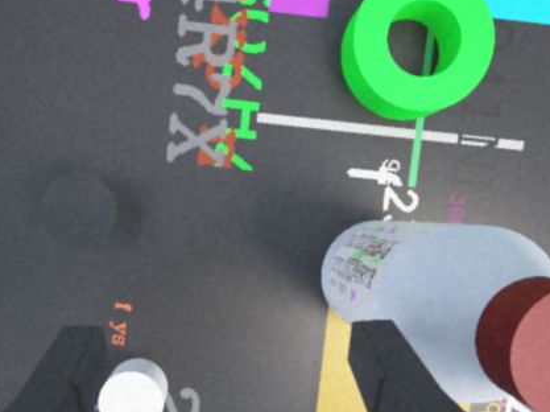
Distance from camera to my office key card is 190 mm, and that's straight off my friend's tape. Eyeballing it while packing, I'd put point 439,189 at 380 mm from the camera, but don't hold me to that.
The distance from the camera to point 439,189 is 224 mm.
